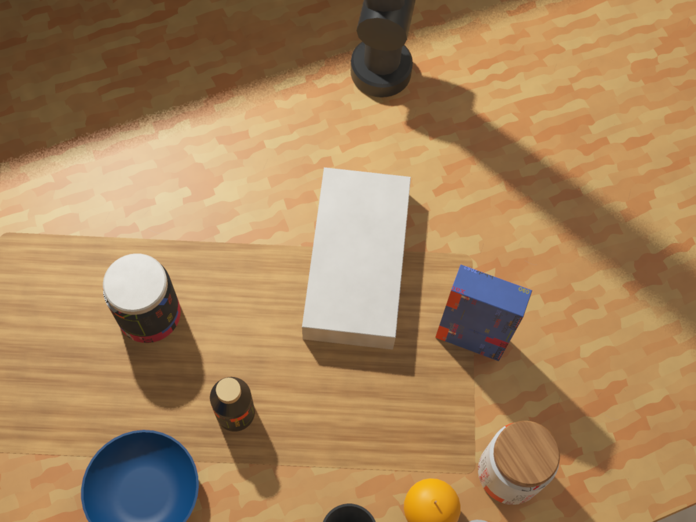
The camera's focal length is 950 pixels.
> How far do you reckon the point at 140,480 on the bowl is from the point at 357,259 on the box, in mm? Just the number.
413
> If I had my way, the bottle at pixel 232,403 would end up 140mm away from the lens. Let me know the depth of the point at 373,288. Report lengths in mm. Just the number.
1310
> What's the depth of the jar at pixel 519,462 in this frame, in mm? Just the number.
1150
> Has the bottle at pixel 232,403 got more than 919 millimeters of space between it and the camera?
Yes.
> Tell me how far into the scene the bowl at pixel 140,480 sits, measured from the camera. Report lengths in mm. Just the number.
1244
